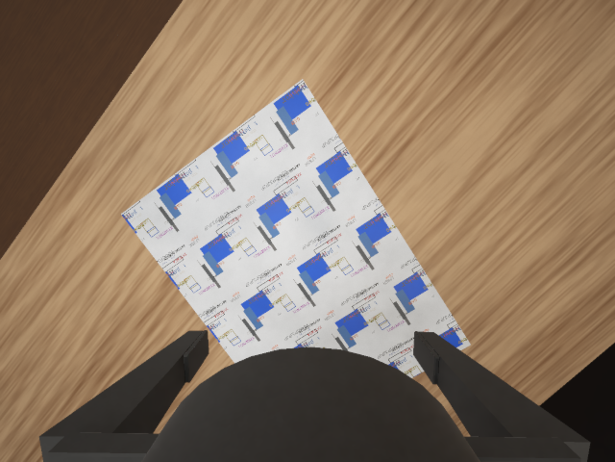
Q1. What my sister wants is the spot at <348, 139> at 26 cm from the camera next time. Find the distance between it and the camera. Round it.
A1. 21 cm

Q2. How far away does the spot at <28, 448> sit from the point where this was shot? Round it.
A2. 26 cm

